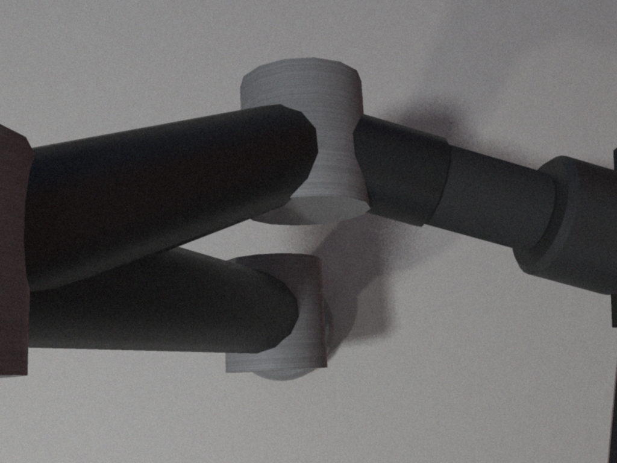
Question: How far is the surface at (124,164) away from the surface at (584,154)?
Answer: roughly 49 cm

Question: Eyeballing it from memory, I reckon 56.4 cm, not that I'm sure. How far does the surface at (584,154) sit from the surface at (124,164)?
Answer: roughly 49 cm

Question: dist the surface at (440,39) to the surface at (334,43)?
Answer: roughly 9.8 cm

